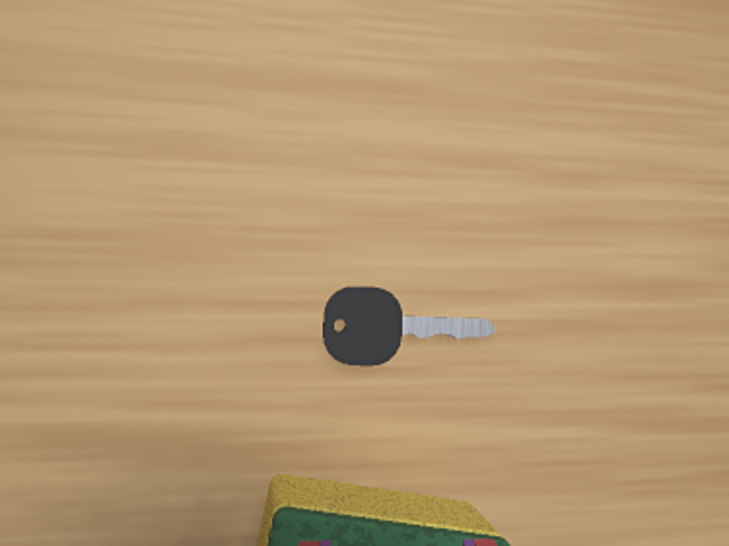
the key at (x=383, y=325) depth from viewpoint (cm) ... 22.7
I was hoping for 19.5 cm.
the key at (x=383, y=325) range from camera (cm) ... 22.7
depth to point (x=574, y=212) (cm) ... 24.1
